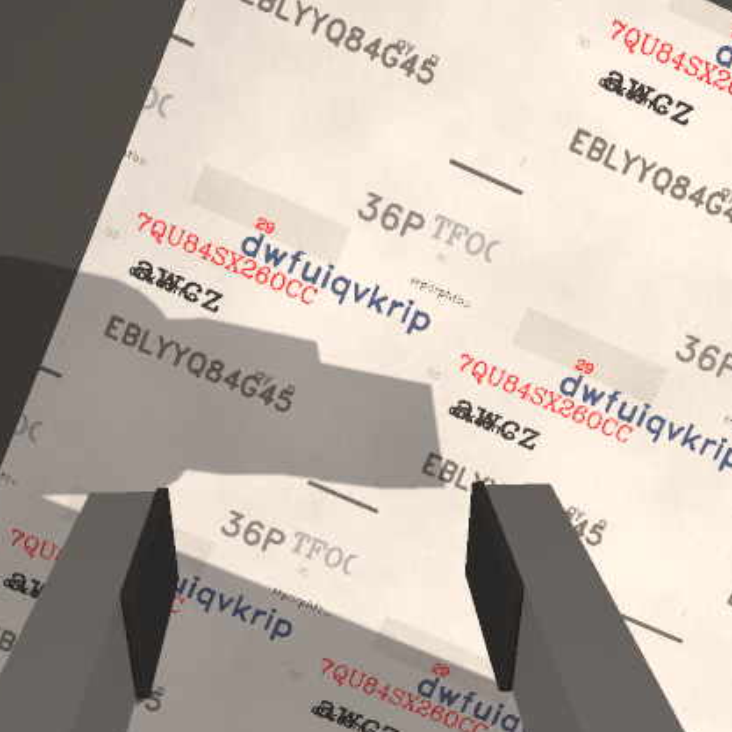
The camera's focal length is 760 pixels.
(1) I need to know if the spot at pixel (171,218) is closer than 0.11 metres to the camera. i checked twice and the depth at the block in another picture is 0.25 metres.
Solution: no
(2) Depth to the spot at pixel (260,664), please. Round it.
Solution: about 0.18 metres
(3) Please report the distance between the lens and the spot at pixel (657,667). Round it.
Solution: about 0.18 metres
